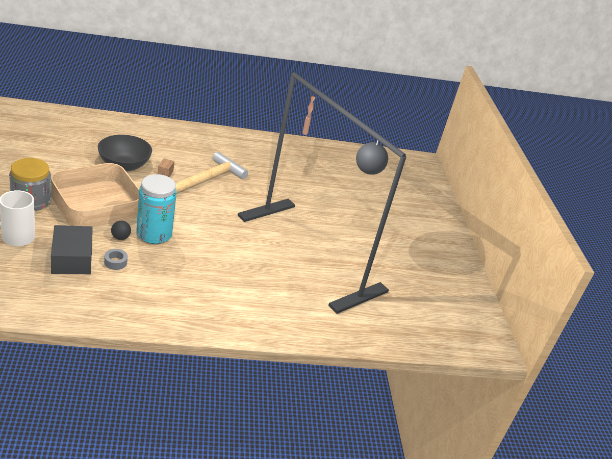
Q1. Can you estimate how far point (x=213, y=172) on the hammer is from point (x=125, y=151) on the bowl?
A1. 0.24 metres.

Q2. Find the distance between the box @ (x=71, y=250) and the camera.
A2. 1.56 metres.

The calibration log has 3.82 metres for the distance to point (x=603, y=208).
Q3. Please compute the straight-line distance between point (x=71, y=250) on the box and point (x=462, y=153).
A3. 1.12 metres.

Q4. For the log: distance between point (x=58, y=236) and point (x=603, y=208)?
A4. 3.05 metres.

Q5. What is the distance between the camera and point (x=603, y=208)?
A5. 3.82 metres.

